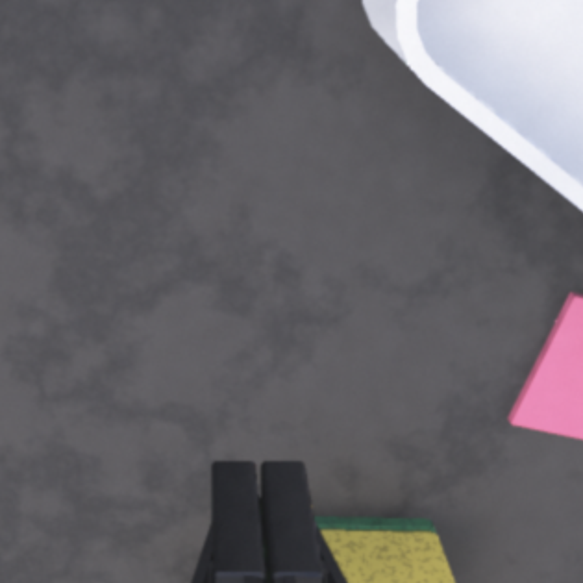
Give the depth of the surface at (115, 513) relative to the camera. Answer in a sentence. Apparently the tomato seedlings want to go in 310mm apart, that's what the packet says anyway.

Along the camera's viewing axis, the surface at (115, 513) is 323mm out.

